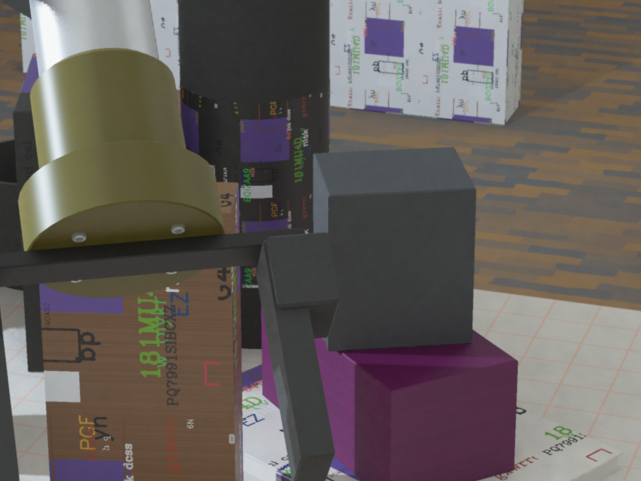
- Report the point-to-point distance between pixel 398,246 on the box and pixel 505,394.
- 0.095 meters
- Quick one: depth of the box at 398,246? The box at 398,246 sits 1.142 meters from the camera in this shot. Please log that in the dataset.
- 1.142 meters
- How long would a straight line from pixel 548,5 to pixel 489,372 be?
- 3.32 meters
